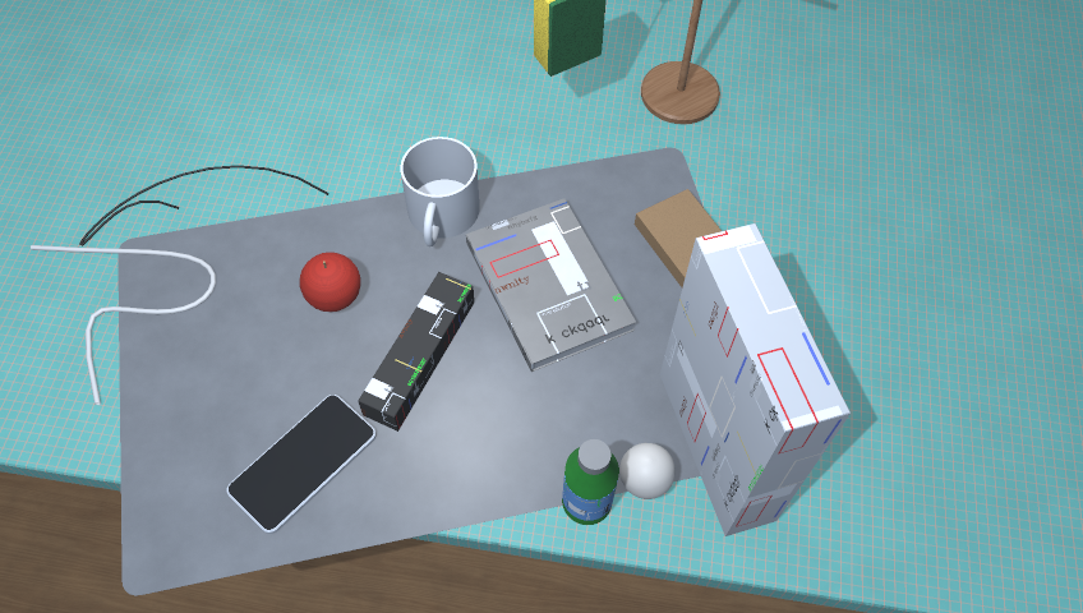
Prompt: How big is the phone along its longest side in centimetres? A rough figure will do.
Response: ~15 cm

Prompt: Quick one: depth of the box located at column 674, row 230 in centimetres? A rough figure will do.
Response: ~117 cm

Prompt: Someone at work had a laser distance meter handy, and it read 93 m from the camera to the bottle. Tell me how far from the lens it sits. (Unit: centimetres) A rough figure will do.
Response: 93 m can't be right. It looks like about 93 cm.

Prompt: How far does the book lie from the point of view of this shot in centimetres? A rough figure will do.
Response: ~113 cm

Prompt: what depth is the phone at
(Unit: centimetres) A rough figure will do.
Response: ~103 cm

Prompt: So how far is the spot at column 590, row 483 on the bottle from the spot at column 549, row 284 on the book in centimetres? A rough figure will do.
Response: ~28 cm

